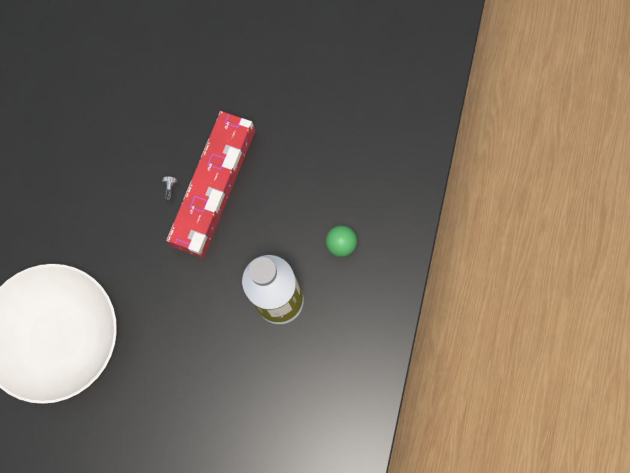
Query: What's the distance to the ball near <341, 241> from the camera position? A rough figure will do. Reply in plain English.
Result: Seen from the camera, the ball near <341, 241> lies at a depth of 51 inches.
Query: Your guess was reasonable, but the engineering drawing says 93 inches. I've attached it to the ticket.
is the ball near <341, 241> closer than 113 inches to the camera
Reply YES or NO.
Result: YES
